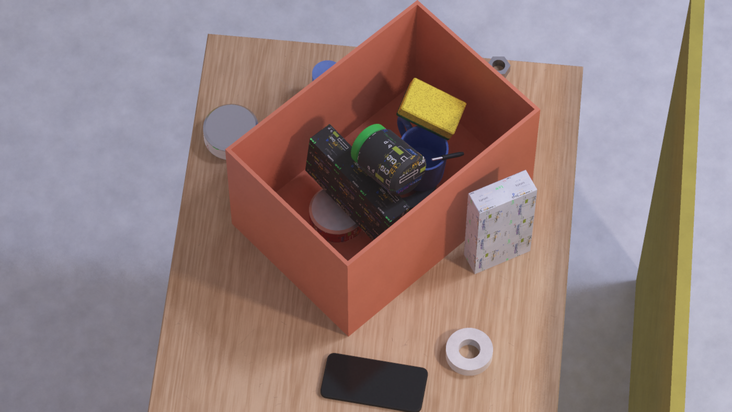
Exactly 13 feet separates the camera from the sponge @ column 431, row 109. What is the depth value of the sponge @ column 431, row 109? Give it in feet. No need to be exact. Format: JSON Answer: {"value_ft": 13}
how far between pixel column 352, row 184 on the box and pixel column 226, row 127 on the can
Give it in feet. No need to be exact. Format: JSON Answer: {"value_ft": 1}
